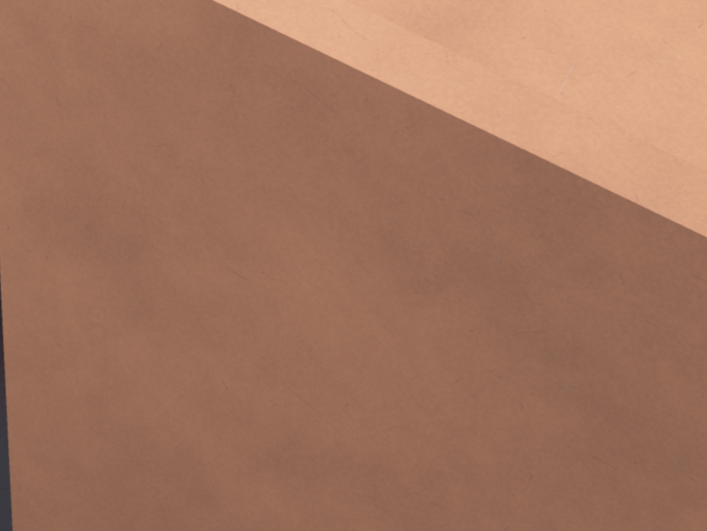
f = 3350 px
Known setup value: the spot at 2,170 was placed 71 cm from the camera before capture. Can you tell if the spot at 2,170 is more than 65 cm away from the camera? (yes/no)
yes
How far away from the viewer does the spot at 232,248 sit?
68 cm
